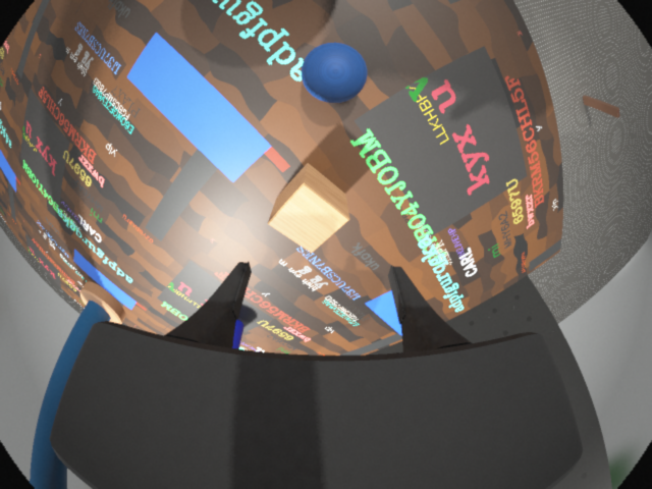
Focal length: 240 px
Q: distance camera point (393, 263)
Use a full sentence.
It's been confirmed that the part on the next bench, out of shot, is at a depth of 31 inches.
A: The distance between the lens and point (393, 263) is 7.9 inches.
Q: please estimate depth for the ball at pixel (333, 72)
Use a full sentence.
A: The camera sees the ball at pixel (333, 72) at a depth of 3.4 inches.
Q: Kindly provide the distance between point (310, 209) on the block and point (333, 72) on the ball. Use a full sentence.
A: The Euclidean distance from point (310, 209) on the block to point (333, 72) on the ball measures 2.8 inches.
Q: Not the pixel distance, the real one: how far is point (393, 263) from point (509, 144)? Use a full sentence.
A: Going straight from point (393, 263) to point (509, 144) covers 5.6 inches.
